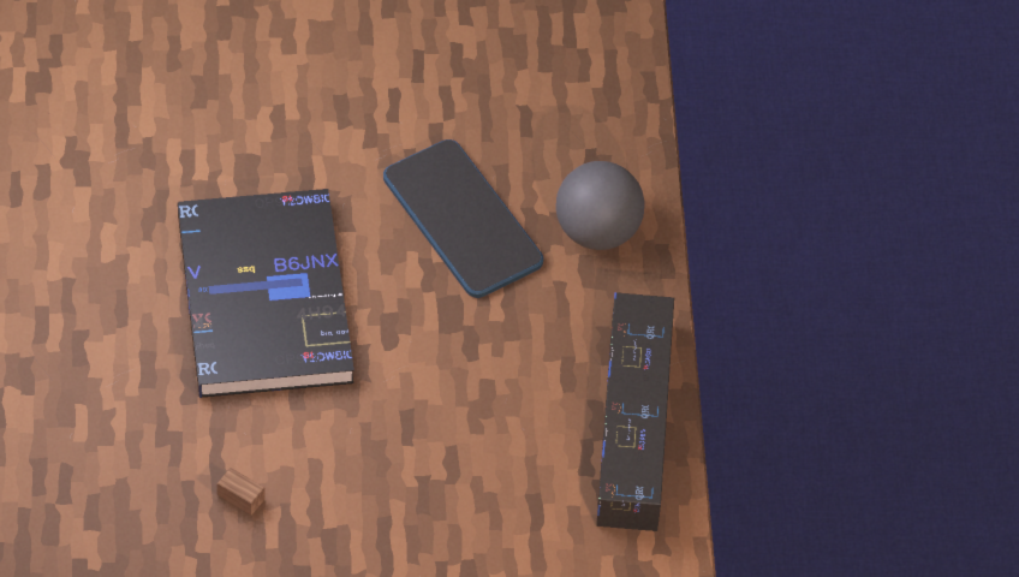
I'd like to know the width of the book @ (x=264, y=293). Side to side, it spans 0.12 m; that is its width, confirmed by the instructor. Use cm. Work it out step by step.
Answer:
Real span ≈ 12.0 cm (from the question)
So the width is 12.0 cm.
